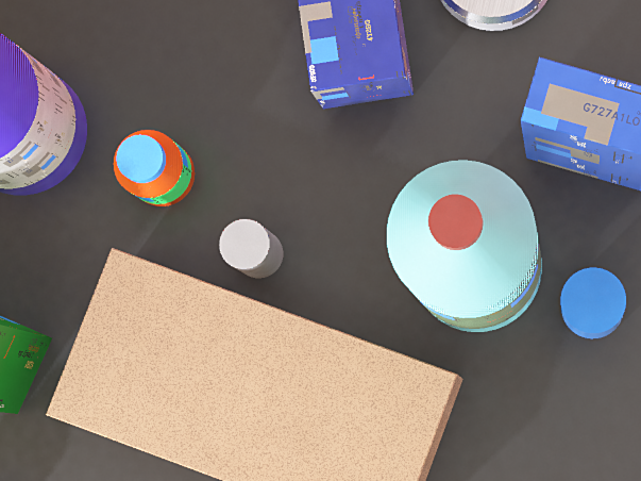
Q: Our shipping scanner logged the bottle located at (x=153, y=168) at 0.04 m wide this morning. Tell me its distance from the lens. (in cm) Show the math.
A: Actual size = 4.0 cm (from the question)
Endpoints: (136, 195), (172, 141)
Size in the image = √((172 − 136)² + (195 − 141)²) = 65 px
Focal length ≈ 2460 px
Depth = focal length × actual size ÷ size in the image = 2460 × 4.0 ÷ 65 = 151.4 cm
